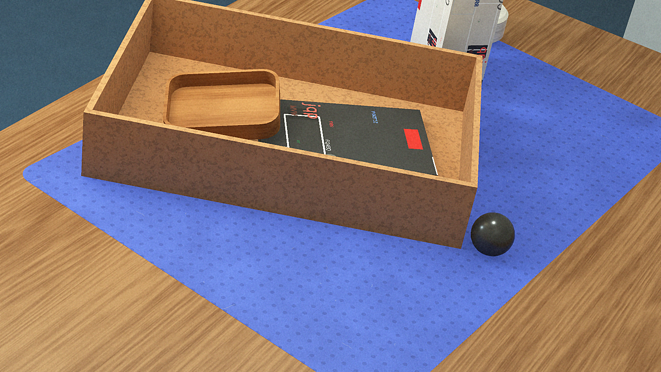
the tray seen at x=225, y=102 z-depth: 1312mm.
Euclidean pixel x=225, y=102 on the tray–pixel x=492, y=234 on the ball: 330mm.
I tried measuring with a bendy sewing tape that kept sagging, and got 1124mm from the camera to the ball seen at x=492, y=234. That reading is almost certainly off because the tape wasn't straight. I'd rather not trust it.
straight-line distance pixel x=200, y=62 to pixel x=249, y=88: 111mm.
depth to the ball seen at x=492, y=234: 1173mm.
